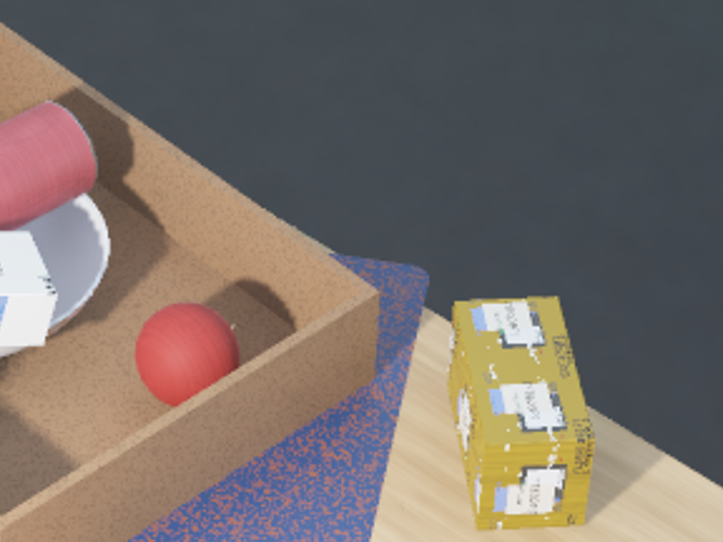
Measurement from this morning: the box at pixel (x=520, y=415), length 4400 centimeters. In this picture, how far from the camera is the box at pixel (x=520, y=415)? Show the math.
4400 centimeters can't be right, so I'll go by the picture.
True span ≈ 14.3 cm
Endpoints: (498, 298), (543, 525)
Apparent span = √((543 - 498)² + (525 - 298)²) = 231 px
Focal length ≈ 2610 px
Depth = focal length × true span / apparent span = 2610 × 14.3 / 231 = 161.6 cm
